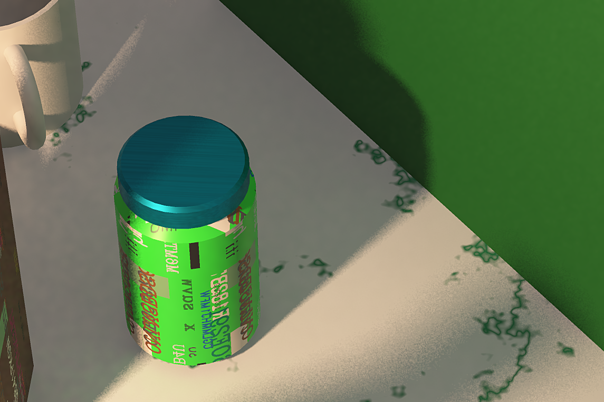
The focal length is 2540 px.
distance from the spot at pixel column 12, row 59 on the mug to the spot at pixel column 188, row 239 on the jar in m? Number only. 0.172
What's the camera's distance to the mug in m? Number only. 1.285
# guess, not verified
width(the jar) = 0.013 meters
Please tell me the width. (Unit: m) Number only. 0.066
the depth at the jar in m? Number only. 1.171
